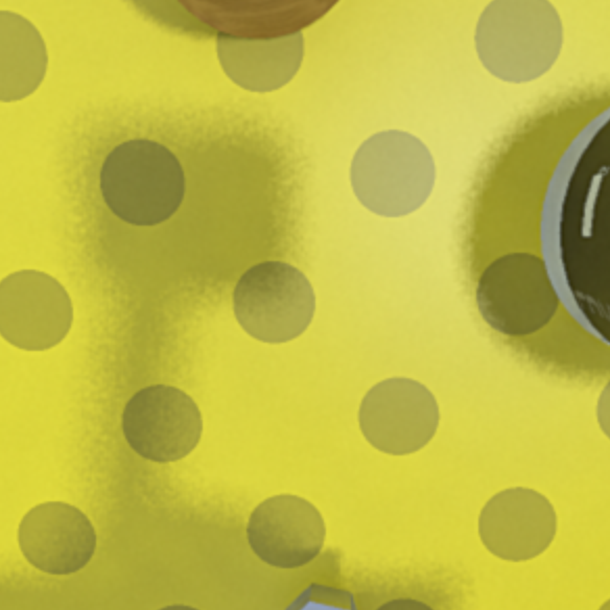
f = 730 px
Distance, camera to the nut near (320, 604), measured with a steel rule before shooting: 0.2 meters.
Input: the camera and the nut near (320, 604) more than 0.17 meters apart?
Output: yes
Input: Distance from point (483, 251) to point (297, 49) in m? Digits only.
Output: 0.07
